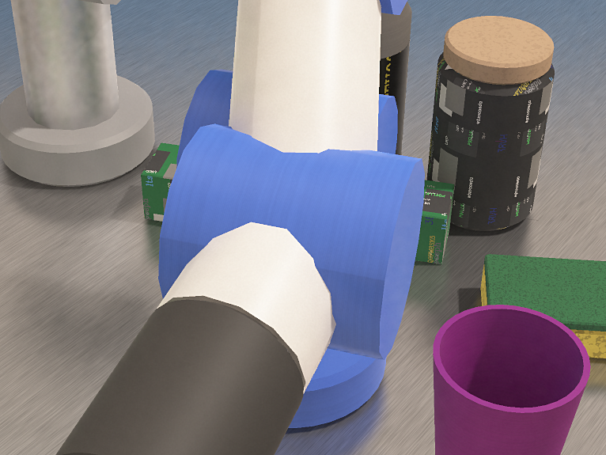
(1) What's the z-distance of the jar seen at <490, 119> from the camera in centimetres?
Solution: 70.7 cm.
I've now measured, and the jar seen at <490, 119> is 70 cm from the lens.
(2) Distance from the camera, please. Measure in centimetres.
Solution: 70 cm.
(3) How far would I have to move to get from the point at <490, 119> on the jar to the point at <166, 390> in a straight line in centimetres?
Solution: 37.8 cm.
